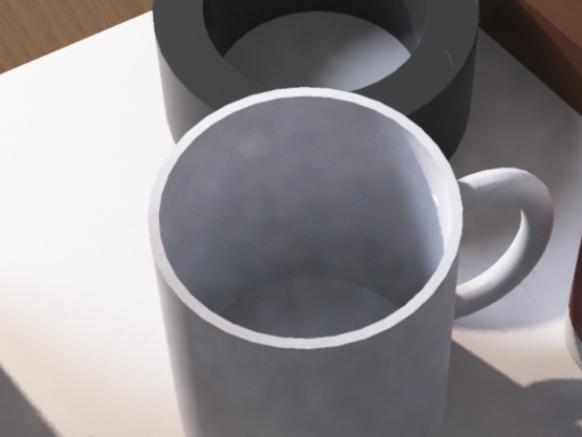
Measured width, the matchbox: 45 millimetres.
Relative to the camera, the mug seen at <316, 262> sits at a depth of 598 millimetres.
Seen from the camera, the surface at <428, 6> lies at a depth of 617 millimetres.
